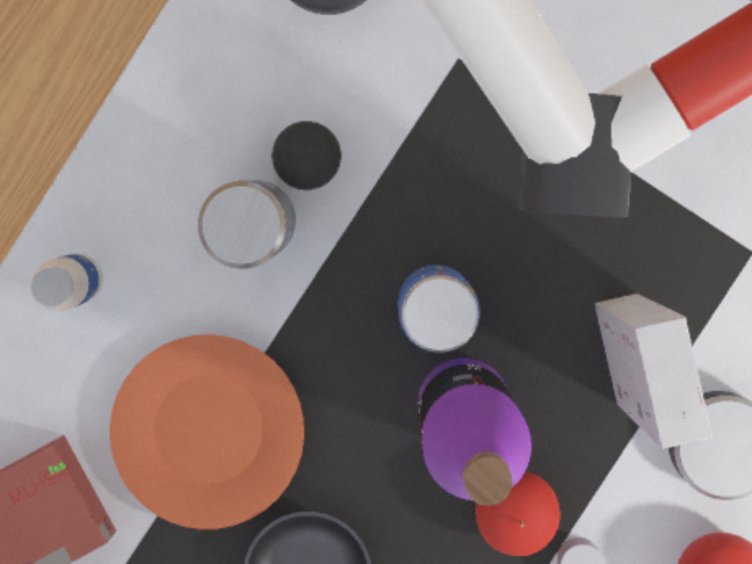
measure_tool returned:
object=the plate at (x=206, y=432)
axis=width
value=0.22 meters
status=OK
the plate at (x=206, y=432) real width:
0.22 meters
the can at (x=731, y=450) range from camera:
1.582 meters
